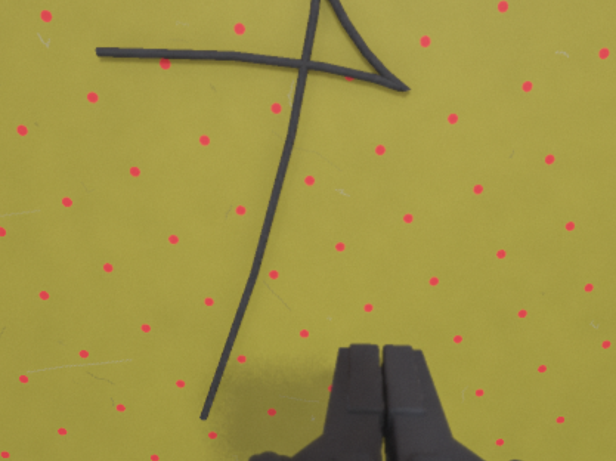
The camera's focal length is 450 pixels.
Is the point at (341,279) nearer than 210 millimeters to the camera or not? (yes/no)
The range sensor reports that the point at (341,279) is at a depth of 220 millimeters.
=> No.
